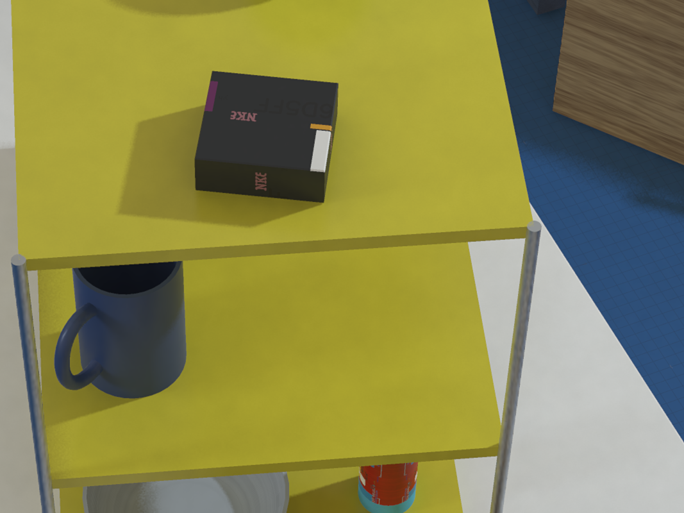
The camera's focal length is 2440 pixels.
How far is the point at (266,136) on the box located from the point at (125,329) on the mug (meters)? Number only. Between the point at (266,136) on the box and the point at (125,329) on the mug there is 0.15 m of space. 0.15
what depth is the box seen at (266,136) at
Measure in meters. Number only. 1.08
